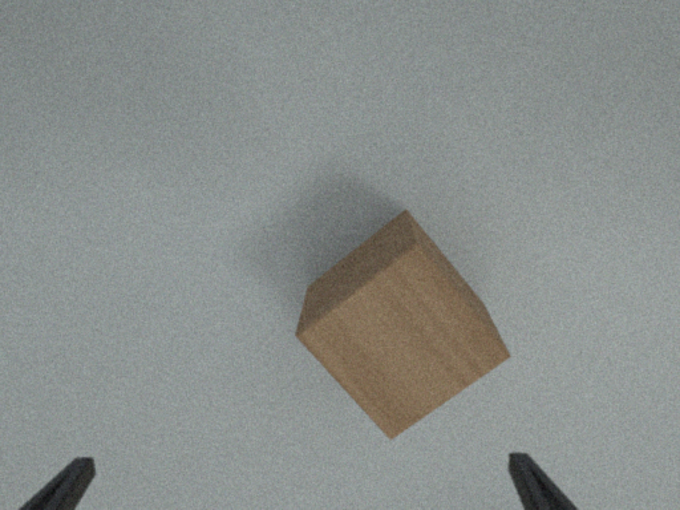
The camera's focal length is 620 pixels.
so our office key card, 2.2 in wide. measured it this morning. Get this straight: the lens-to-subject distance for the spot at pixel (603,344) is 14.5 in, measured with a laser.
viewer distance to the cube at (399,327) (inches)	11.5
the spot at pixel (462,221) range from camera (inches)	13.8
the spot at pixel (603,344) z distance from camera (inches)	14.5
